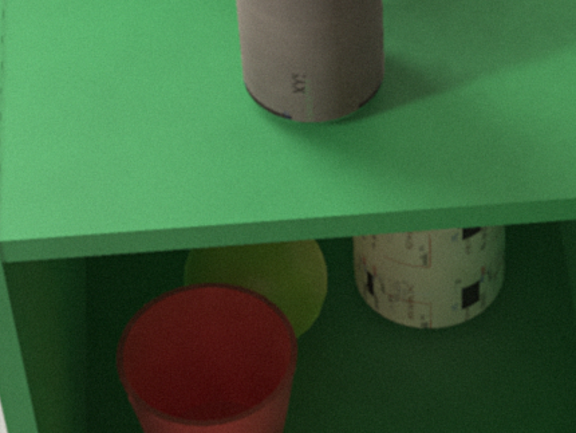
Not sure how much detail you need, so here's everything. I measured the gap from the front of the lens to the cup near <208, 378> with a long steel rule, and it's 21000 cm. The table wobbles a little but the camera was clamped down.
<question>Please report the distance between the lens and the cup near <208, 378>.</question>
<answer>About 118.2 cm, going by the photo. Is 21000 cm a typo?</answer>
